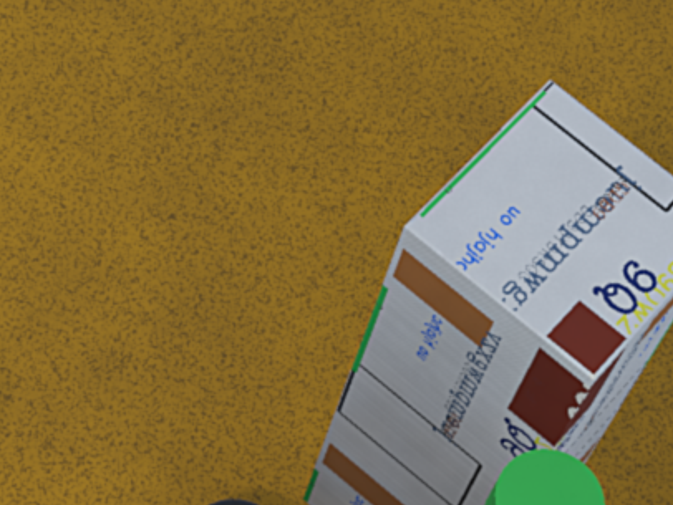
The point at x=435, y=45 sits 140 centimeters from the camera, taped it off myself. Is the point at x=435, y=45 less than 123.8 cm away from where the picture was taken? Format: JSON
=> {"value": false}
